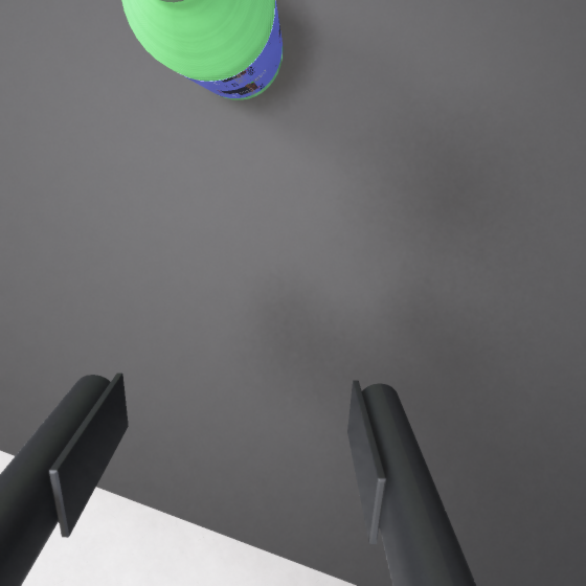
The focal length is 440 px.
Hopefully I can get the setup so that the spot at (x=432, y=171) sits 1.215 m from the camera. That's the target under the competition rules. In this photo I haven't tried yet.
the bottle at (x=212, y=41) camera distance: 0.18 m
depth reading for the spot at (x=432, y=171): 0.337 m
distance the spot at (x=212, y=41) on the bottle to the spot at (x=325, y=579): 0.634 m
